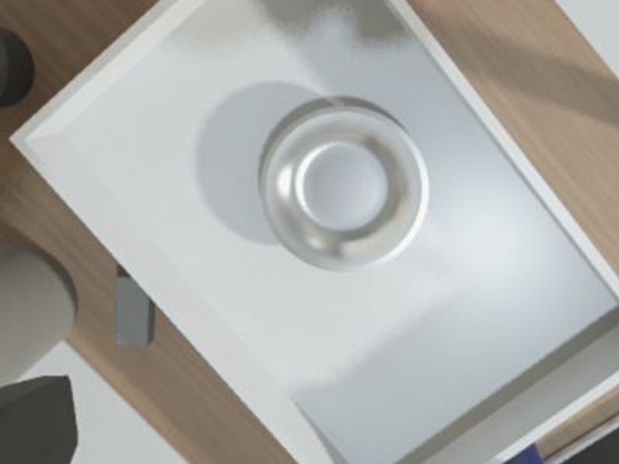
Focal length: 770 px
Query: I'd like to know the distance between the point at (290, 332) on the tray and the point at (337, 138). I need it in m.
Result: 0.112 metres
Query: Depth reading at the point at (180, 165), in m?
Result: 0.418 metres
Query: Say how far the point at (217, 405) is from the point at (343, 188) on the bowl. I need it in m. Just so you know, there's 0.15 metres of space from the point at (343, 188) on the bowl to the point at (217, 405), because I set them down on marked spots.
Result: 0.15 metres
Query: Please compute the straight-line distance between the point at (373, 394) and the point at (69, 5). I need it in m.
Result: 0.269 metres
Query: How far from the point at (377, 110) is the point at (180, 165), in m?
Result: 0.11 metres
